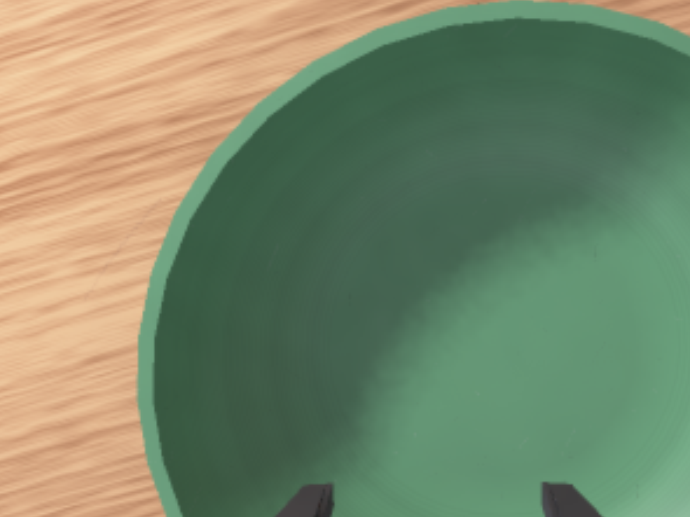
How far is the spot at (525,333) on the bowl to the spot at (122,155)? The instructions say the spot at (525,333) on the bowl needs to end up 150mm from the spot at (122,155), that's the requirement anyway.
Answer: 96mm.
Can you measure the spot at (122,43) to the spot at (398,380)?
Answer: 94mm.
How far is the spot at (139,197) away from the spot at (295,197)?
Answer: 41mm.
